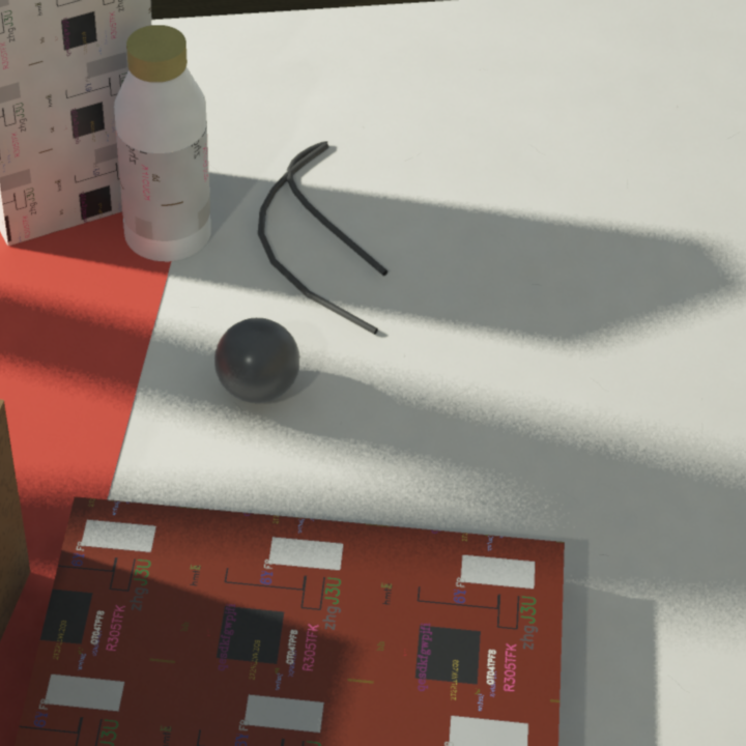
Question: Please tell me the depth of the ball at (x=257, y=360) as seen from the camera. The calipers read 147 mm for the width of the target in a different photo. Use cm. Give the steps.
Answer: Physical size ≈ 4.2 cm
Edge pixels: (214, 360), (299, 360)
Apparent size = 299 − 214 = 85 px
Focal length ≈ 2030 px
Depth = focal length × physical size / apparent size = 2030 × 4.2 / 85 = 100.3 cm
